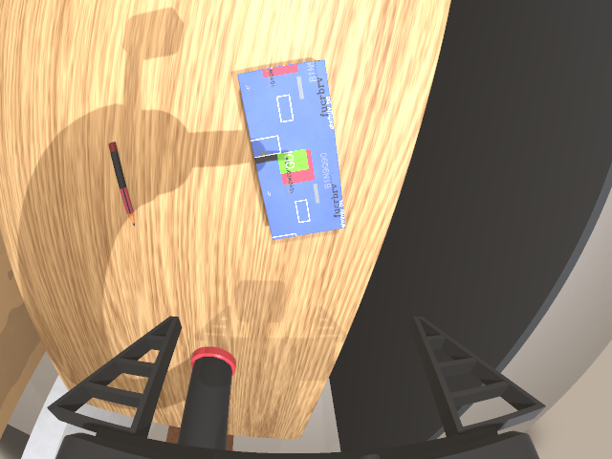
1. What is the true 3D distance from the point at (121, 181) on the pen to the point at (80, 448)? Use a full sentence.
The point at (121, 181) on the pen and the point at (80, 448) are 39.5 cm apart.
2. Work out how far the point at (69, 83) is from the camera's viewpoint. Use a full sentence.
In camera coordinates, the point at (69, 83) has a depth of 30.3 cm.
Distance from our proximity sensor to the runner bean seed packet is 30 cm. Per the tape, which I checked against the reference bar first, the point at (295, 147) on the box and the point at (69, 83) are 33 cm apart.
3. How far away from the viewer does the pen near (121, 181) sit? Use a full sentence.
The pen near (121, 181) is at a depth of 36.9 cm.
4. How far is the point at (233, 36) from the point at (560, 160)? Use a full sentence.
The 3D distance between the point at (233, 36) and the point at (560, 160) comes to 40.4 cm.
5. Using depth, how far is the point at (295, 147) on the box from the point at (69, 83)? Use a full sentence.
Going straight from the point at (295, 147) on the box to the point at (69, 83) covers 33 cm.
